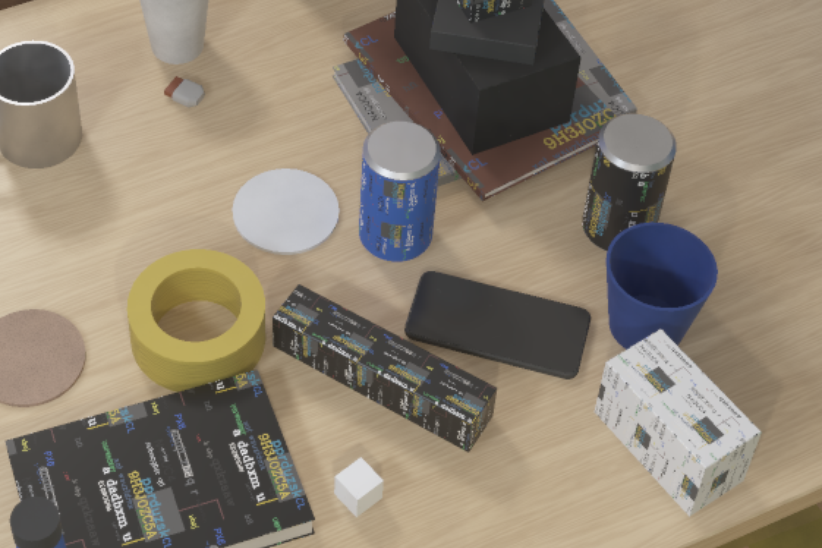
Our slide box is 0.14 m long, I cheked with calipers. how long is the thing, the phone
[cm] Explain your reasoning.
Depth ~ 151.6 cm
Opposite edges: (412, 303), (584, 346)
Span in pixels = sqrt((584 - 412)**2 + (346 - 303)**2) = 177 px
Focal length ~ 1770 px
Real span = depth * span in pixels / focal length = 151.6 * 177 / 1770 = 15.2 cm
